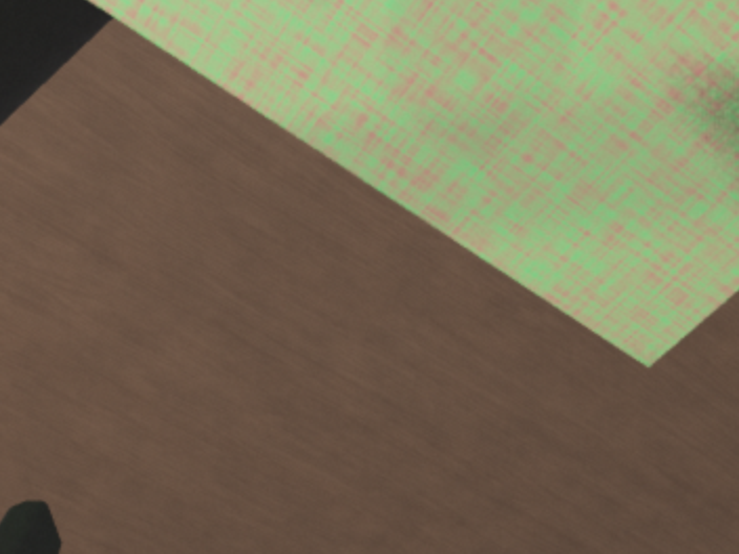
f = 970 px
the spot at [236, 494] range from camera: 1.543 m
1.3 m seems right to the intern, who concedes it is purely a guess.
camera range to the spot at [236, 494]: 1.543 m
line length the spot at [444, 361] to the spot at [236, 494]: 0.435 m
